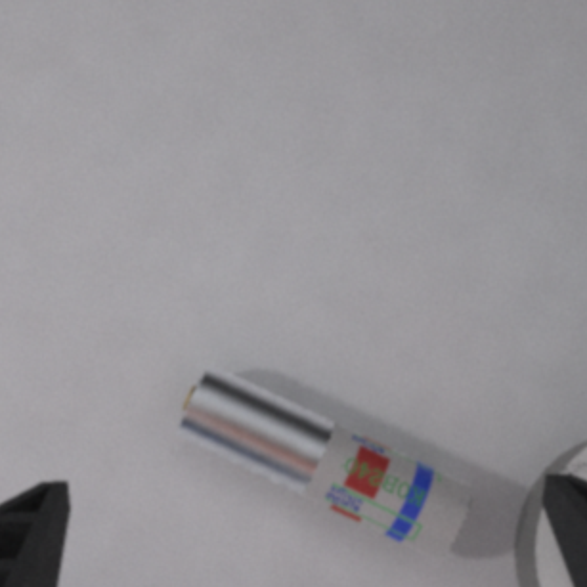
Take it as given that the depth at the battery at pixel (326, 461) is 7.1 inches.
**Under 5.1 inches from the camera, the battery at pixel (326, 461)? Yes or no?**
no

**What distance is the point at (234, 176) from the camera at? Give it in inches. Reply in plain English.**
The camera is 8.3 inches from the point at (234, 176).

